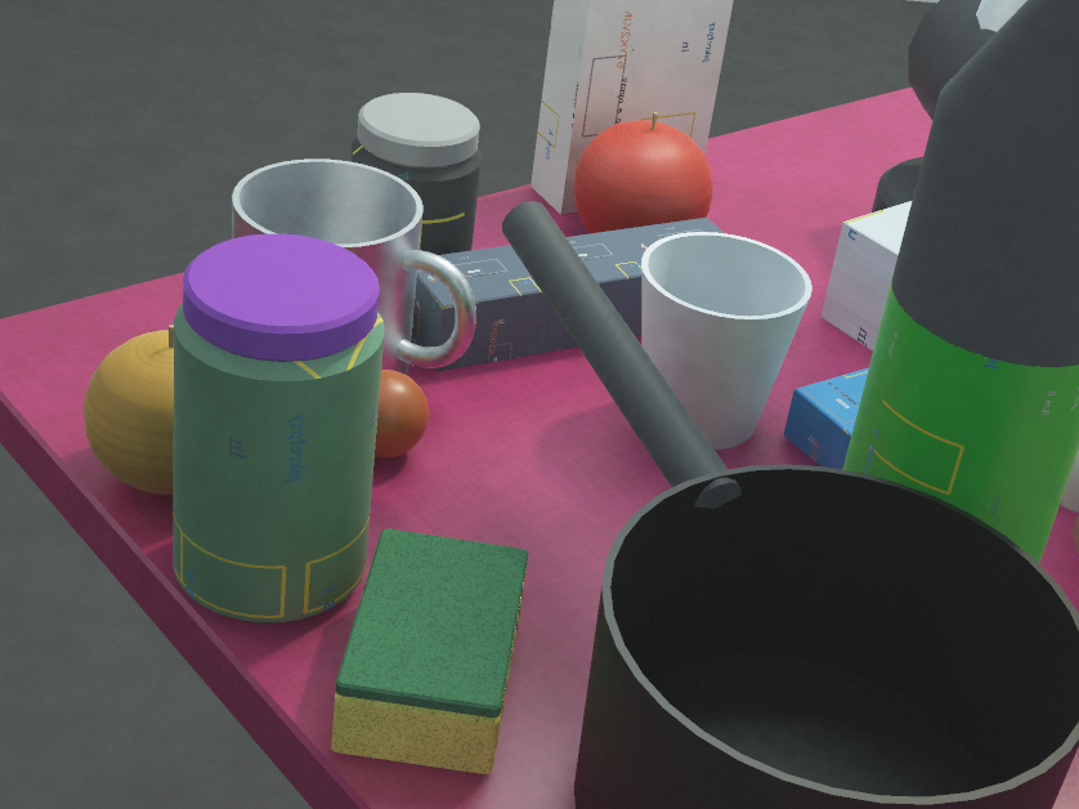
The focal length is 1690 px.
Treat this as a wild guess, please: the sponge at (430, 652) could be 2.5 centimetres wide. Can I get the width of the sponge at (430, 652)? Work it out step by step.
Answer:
Depth ≈ 61.6 cm
Opposite edges: (349, 638), (510, 663)
Size in pixels = √((510 − 349)² + (663 − 638)²) = 163 px
Real size = depth × size in pixels / focal length = 61.6 × 163 / 1690 = 5.9 cm
